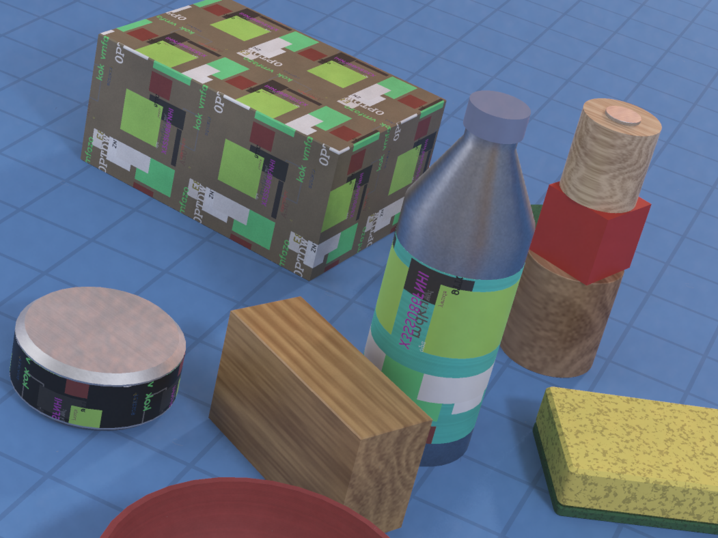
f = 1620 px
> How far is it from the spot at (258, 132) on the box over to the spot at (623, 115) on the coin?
roughly 8.5 inches
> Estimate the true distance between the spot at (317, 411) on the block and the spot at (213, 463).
roughly 3 inches
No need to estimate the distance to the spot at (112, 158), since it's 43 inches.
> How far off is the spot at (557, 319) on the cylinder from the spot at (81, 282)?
roughly 11.3 inches
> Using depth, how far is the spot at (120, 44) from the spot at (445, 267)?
roughly 13.2 inches
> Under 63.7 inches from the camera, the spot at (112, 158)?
yep
